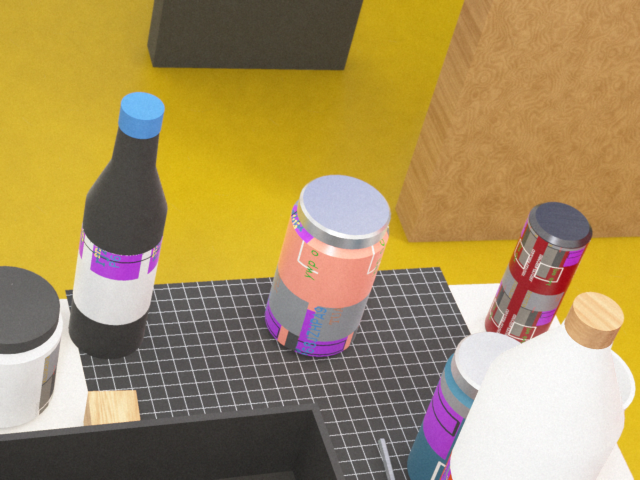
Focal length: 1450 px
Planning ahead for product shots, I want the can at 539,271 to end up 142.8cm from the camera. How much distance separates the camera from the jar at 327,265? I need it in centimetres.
110 cm
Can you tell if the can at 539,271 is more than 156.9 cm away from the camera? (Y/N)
N
